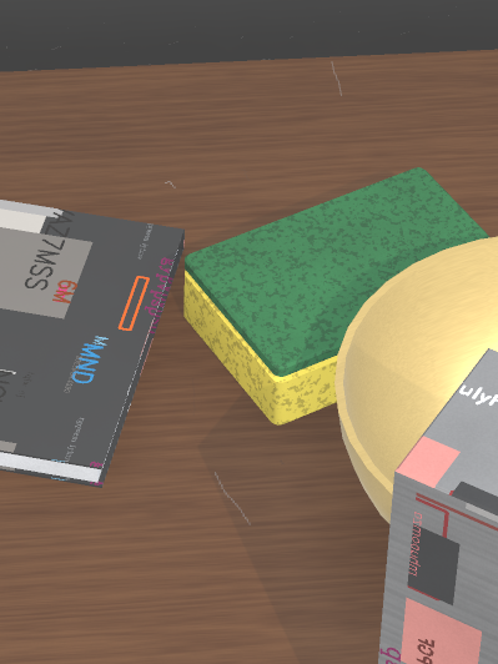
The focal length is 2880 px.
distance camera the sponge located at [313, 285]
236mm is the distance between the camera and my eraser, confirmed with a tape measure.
Roughly 1090mm
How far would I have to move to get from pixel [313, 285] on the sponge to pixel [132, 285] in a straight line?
Roughly 75mm
